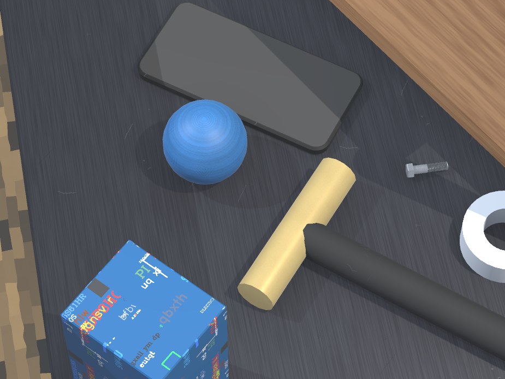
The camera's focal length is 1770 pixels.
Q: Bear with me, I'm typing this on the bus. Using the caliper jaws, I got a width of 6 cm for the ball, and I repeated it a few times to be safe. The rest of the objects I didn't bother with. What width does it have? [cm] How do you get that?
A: Actual span = 6.0 cm, as given
So the width is 6.0 cm.
